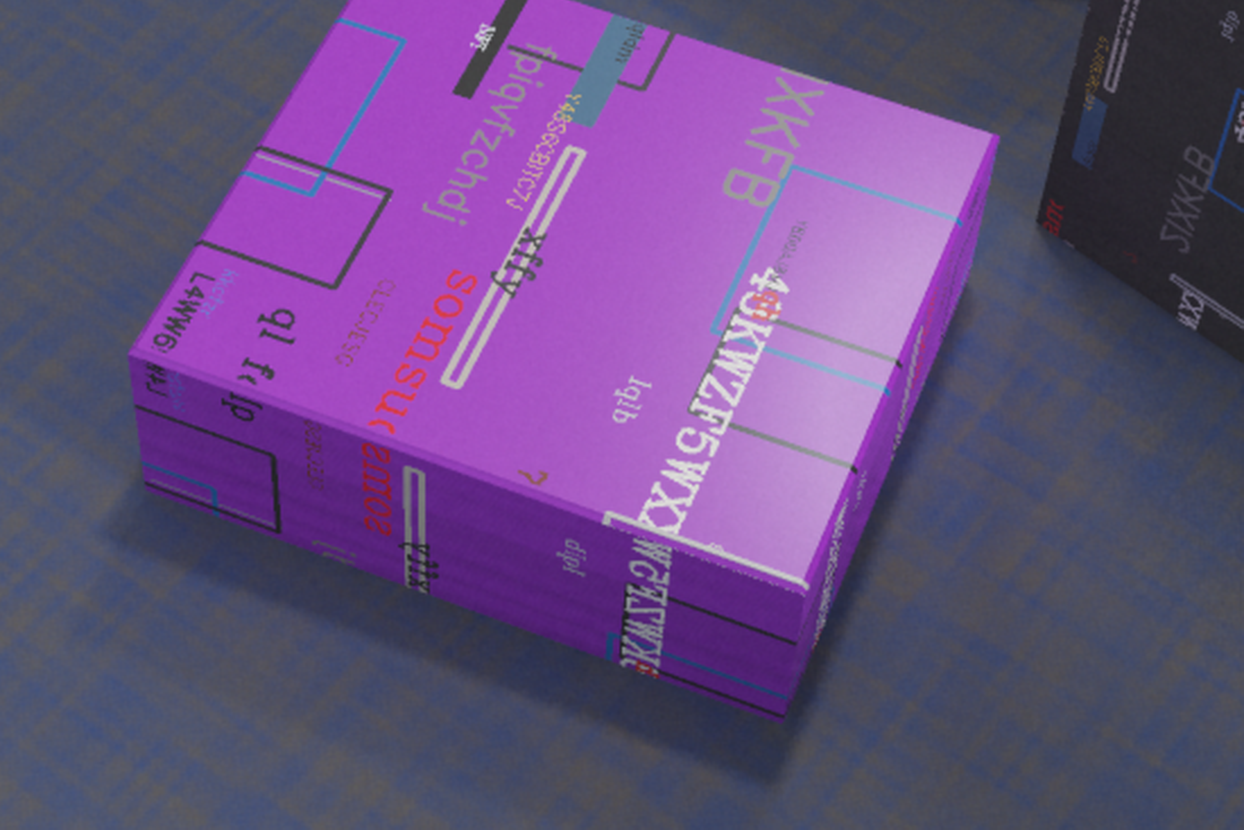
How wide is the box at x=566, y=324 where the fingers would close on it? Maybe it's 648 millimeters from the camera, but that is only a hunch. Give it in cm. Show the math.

Distance ≈ 37.4 cm
Endpoints: (231, 188), (900, 433)
Size in pixels = √((900 − 231)² + (433 − 188)²) = 712 px
Focal length ≈ 3050 px
Actual size = distance × size in pixels ÷ focal length = 37.4 × 712 ÷ 3050 = 8.7 cm
